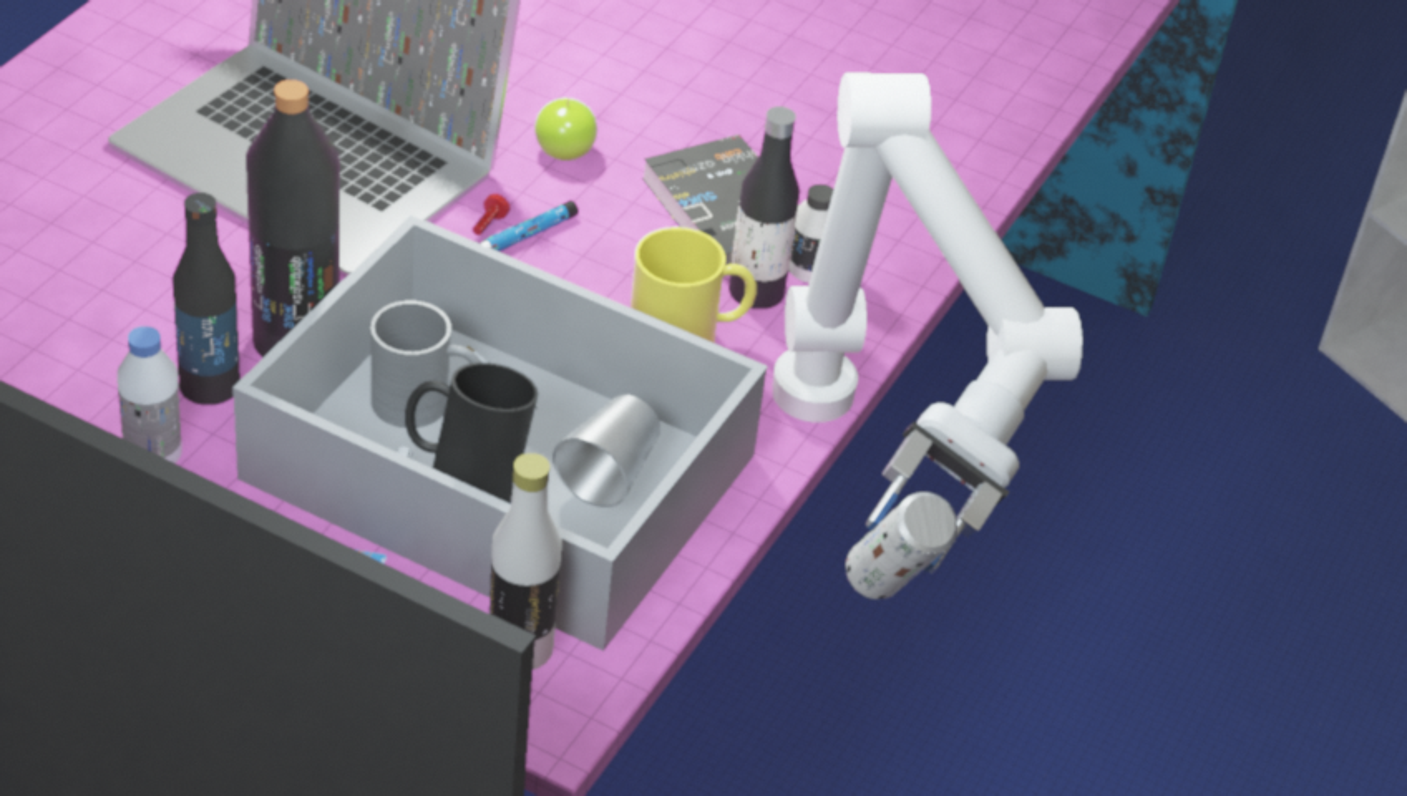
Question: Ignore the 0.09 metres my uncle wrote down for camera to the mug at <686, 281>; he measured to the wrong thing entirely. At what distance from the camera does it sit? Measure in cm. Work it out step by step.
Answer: True size: about 12.7 cm
Edge pixels: (636, 257), (750, 306)
Size in pixels = sqrt((750 - 636)^2 + (306 - 257)^2) = 124 px
Focal length: about 2620 px
Distance = focal length * true size / size in pixels = 2620 * 12.7 / 124 = 268.3 cm
